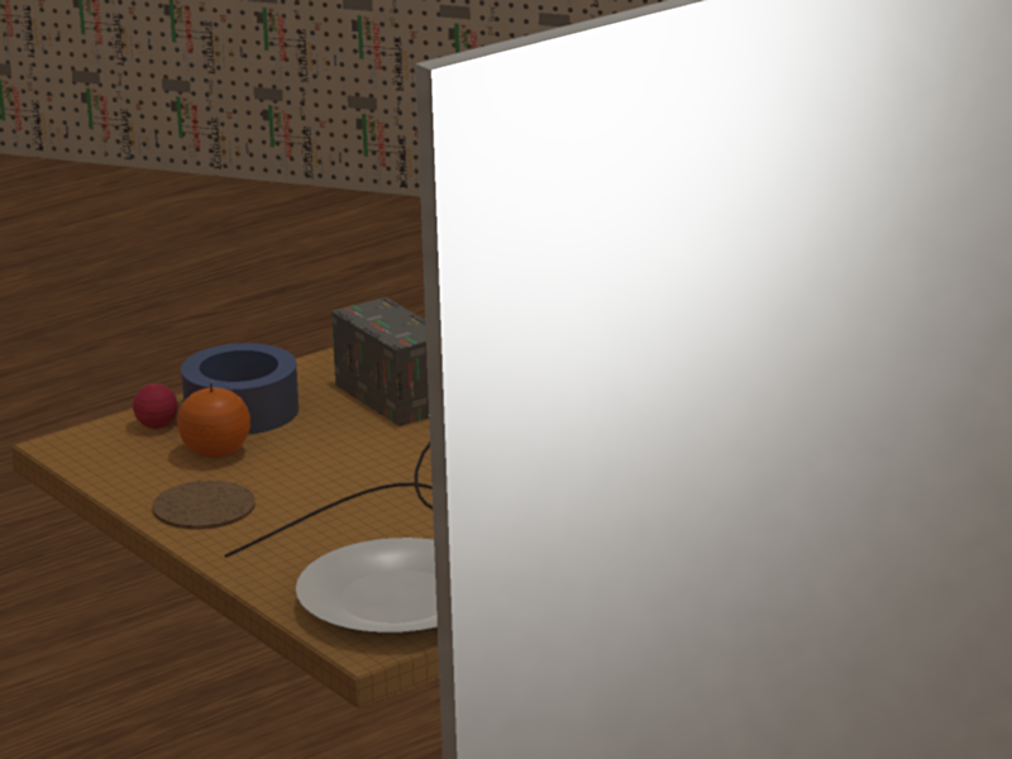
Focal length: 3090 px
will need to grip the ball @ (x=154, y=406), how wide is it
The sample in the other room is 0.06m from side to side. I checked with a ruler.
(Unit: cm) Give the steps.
Depth ~ 292.6 cm
Opposite edges: (133, 406), (177, 406)
Span in the image = 177 - 133 = 44 px
Real span = depth * span in the image / focal length = 292.6 * 44 / 3090 = 4.2 cm
